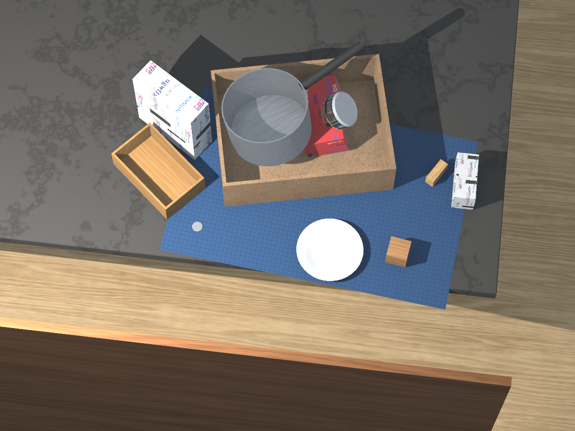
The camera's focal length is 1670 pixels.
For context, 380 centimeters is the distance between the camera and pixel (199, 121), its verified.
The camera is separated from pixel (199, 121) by 380 centimeters.
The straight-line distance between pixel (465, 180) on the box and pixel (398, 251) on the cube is 23 centimeters.
